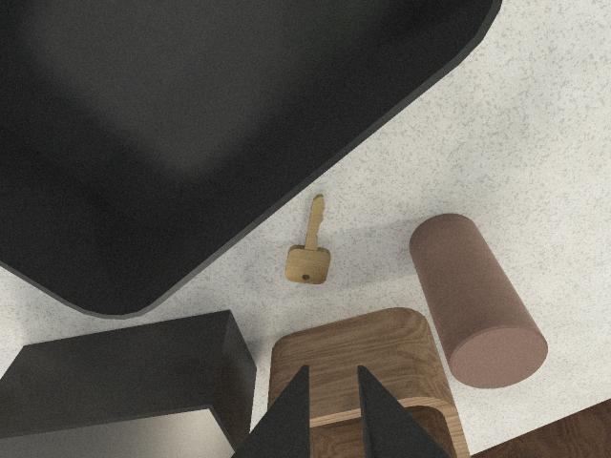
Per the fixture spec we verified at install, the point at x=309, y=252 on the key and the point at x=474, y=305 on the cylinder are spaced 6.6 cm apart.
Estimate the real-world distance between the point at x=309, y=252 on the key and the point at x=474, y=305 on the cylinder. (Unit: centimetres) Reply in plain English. Going straight from the point at x=309, y=252 on the key to the point at x=474, y=305 on the cylinder covers 6.6 cm.
